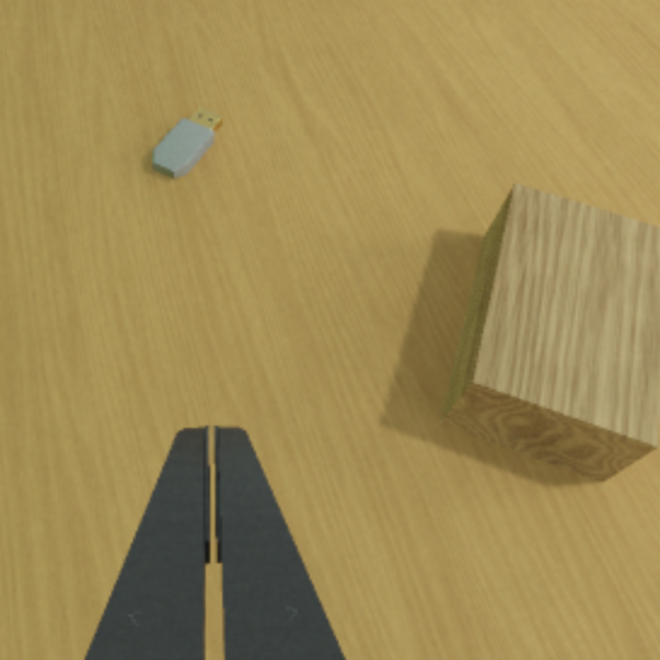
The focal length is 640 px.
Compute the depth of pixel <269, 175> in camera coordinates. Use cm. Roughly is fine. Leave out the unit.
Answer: 28
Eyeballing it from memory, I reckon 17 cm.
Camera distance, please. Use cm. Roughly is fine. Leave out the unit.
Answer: 28
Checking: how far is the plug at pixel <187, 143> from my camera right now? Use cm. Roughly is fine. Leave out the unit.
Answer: 27
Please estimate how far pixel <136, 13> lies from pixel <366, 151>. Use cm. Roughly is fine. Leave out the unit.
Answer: 15
